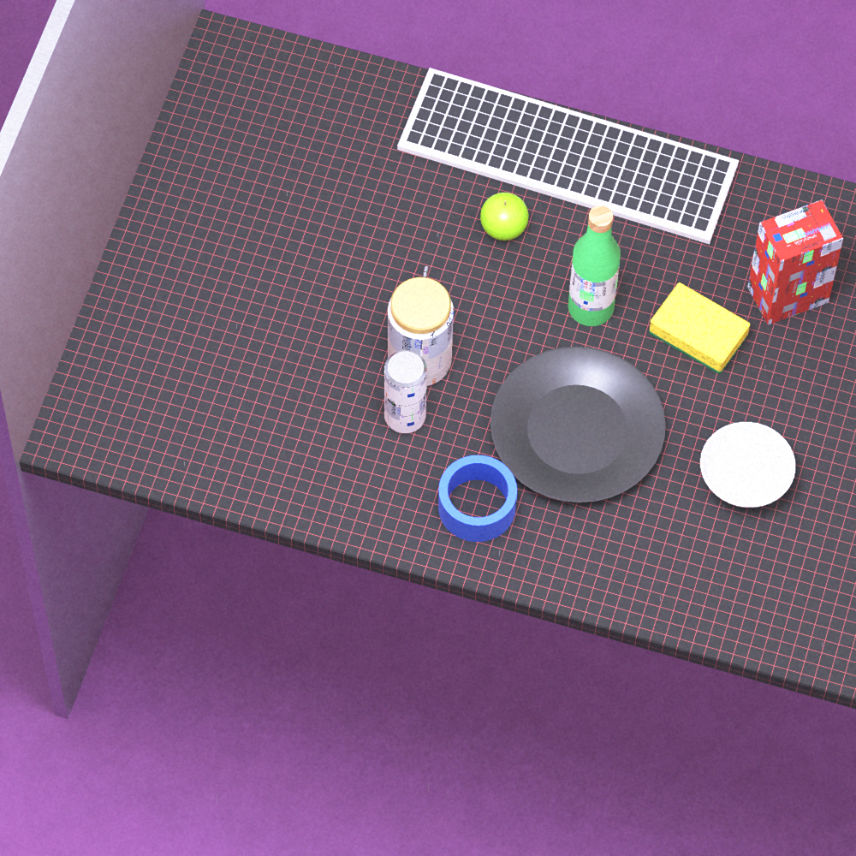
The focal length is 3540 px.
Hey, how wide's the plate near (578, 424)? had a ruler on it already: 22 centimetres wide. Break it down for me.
Actual size ~ 22.0 cm (given)
So the width is 22.0 cm.
